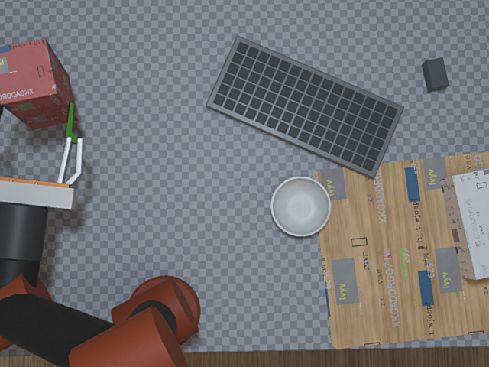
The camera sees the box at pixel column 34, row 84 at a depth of 33 in.
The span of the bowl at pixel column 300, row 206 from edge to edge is 4 in.
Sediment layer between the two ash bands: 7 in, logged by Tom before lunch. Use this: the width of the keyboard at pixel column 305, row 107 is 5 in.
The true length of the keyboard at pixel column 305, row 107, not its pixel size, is 11 in.
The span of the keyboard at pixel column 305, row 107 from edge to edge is 5 in.
